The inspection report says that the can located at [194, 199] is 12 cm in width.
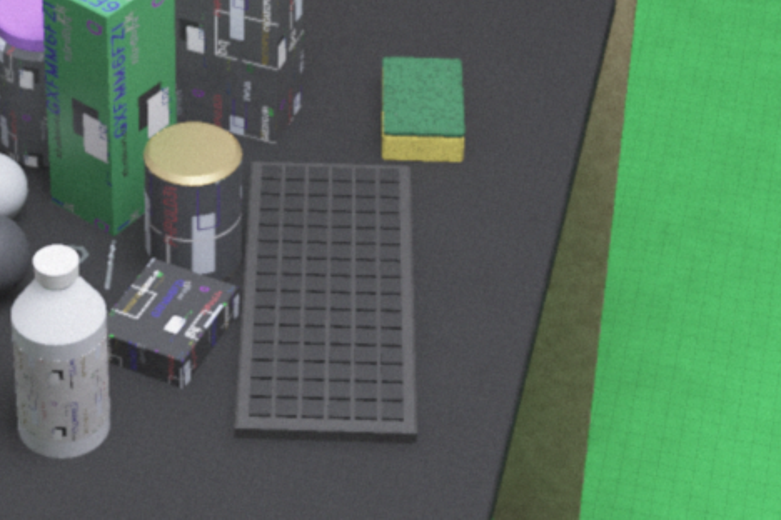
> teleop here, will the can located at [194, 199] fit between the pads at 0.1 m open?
No
